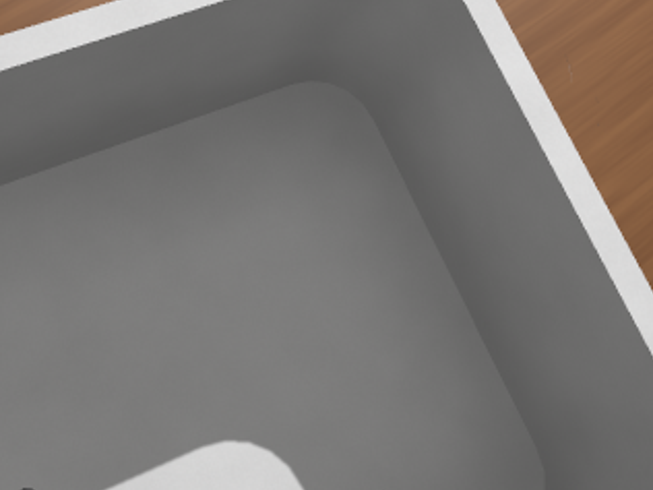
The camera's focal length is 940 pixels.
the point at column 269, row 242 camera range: 26.8 cm
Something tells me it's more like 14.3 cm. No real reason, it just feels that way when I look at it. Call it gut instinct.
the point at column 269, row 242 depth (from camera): 26.8 cm
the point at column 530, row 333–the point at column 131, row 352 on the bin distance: 10.5 cm
